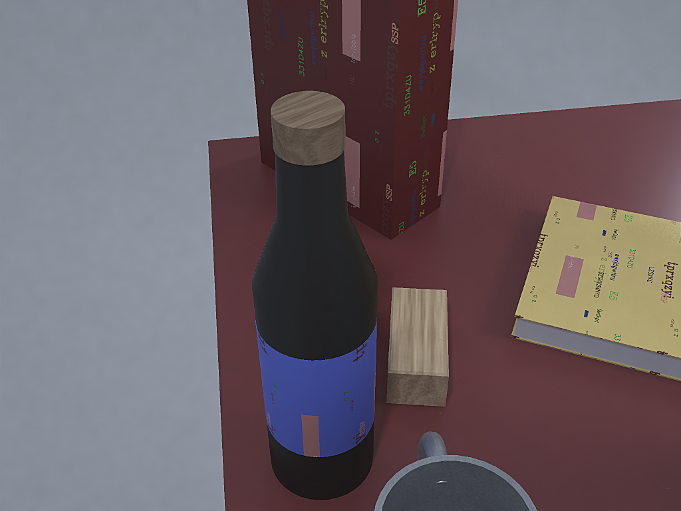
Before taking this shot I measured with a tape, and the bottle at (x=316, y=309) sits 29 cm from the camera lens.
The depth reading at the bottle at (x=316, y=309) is 29 cm.
